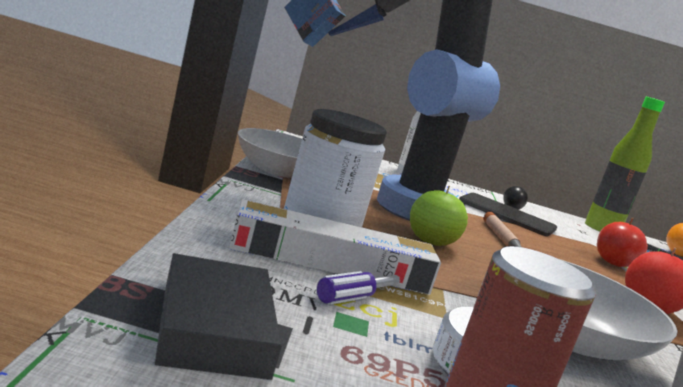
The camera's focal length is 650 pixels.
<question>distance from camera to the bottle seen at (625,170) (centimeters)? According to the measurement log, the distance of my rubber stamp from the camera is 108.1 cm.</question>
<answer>106.3 cm</answer>
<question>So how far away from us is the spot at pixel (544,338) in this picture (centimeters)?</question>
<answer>38.6 cm</answer>
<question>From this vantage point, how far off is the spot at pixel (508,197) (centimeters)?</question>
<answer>105.4 cm</answer>
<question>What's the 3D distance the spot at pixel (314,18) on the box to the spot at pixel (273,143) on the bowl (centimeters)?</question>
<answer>22.9 cm</answer>
